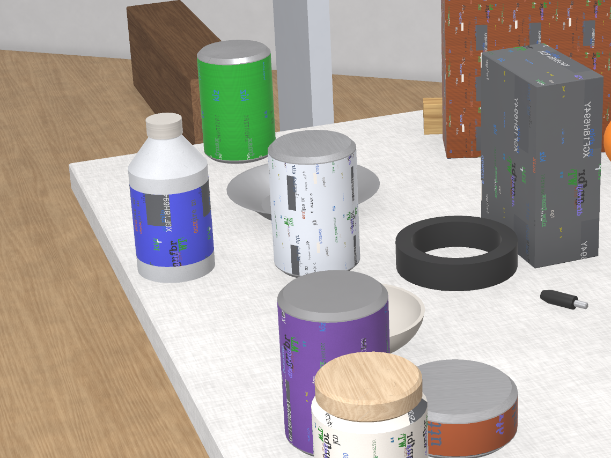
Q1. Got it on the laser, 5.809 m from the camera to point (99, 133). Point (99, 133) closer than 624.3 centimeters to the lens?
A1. Yes.

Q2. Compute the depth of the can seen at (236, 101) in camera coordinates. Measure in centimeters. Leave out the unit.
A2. 200.4

